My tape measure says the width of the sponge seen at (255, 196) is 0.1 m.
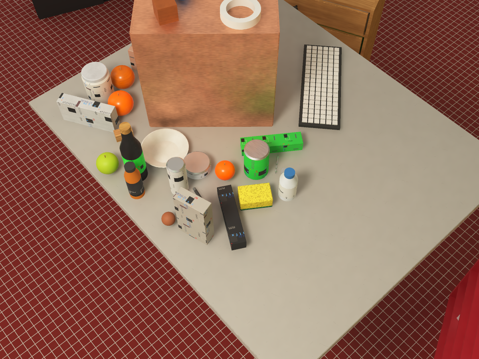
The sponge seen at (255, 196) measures 0.1 m across.
